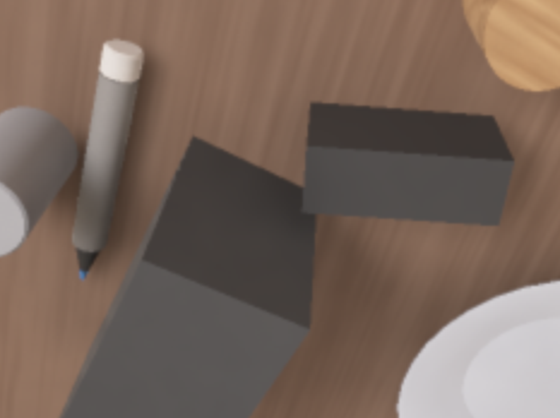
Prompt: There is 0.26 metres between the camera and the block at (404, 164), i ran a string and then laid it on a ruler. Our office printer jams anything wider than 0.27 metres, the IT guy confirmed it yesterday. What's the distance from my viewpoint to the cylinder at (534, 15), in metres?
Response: 0.222 metres

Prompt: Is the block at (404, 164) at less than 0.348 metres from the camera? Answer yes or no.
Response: yes

